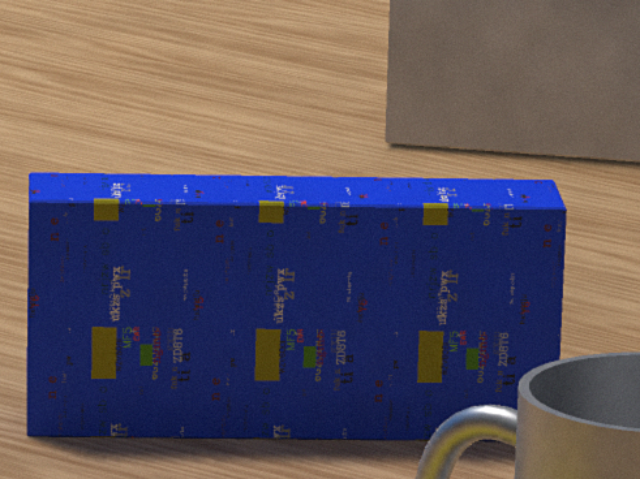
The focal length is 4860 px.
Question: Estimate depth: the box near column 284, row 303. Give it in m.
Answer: 1.65 meters

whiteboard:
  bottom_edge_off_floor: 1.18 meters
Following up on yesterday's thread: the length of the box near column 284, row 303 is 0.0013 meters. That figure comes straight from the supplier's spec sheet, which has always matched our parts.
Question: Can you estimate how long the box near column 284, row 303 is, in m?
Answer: About 0.18 meters, going by the photo. Is 0.0013 meters a typo?

